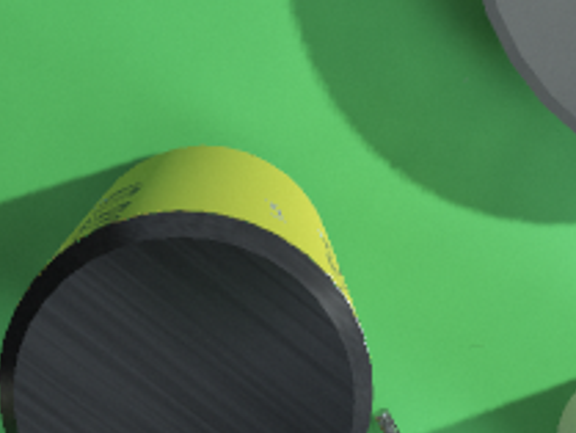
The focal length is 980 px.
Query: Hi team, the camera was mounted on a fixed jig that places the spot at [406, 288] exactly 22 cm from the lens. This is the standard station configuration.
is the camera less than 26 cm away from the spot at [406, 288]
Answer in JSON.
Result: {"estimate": true}
